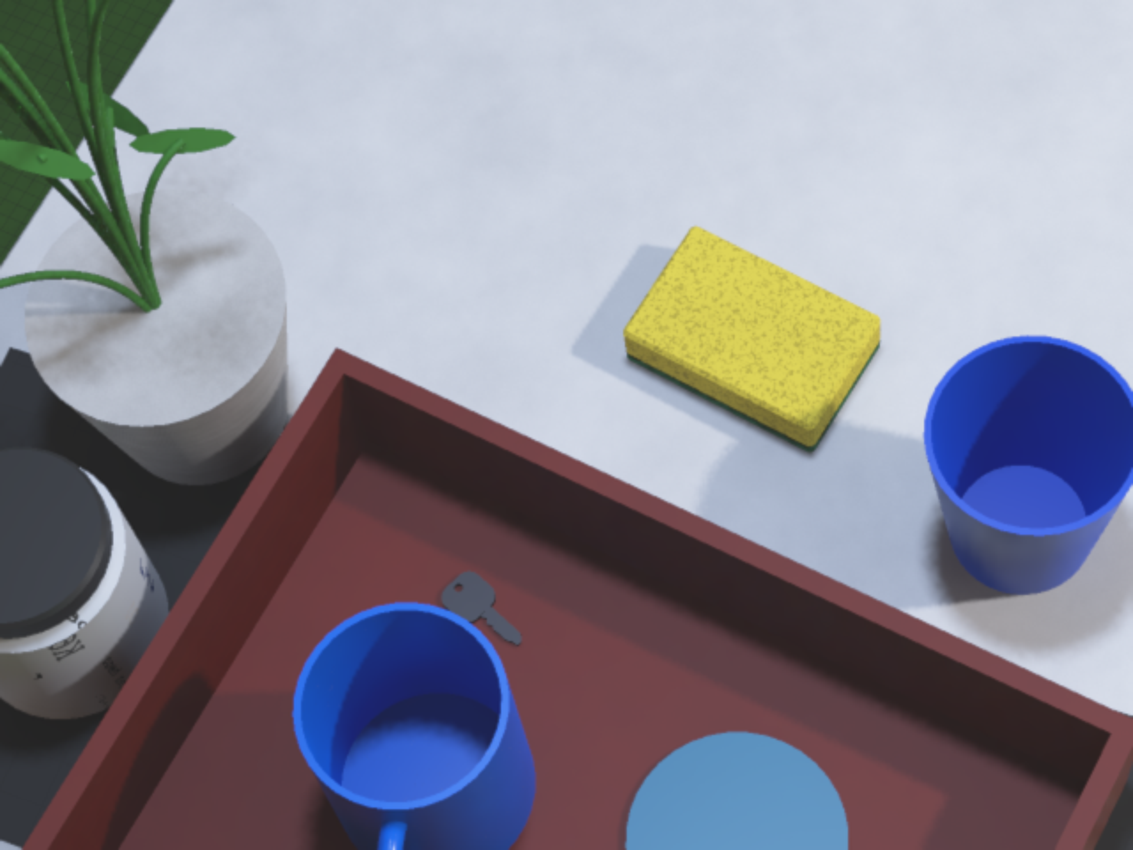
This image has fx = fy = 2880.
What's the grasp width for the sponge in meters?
0.07 m.

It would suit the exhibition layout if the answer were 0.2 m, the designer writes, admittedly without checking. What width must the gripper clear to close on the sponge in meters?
0.07 m.

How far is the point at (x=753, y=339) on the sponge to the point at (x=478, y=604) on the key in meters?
0.17 m.

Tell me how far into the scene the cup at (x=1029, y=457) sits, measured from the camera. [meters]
1.28 m.

